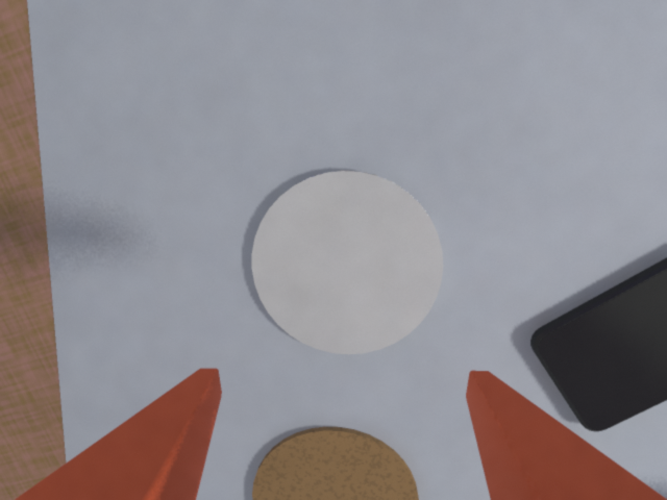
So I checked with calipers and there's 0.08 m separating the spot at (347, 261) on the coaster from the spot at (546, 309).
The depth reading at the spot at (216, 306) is 0.19 m.
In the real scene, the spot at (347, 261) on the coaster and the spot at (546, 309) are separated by 0.08 m, point to point.
